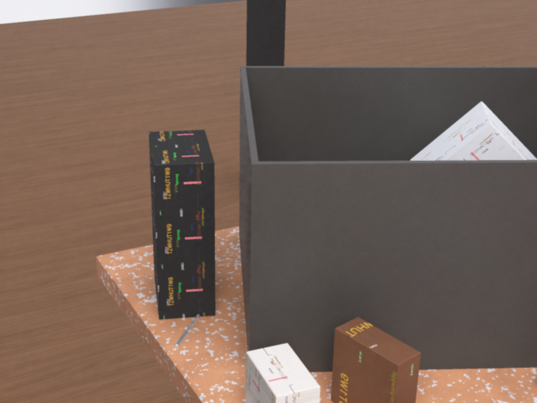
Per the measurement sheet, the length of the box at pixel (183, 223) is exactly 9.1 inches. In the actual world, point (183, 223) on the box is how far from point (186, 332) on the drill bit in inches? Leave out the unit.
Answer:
5.2
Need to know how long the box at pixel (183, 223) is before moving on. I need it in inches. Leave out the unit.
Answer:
9.1
